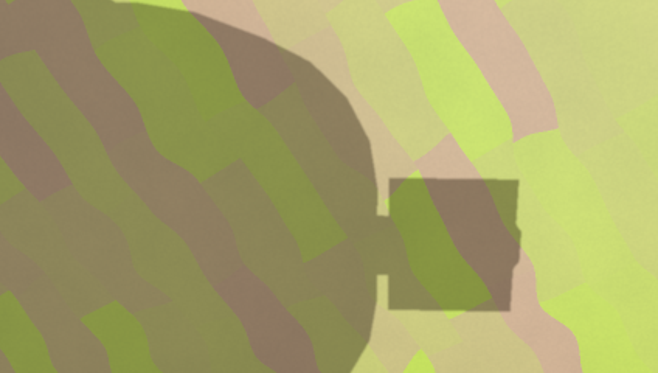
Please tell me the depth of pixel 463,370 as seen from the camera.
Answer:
approx. 8 inches
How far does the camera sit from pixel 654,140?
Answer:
approx. 7.2 inches
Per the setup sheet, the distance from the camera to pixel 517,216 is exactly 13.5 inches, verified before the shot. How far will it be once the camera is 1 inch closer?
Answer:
12.5 inches
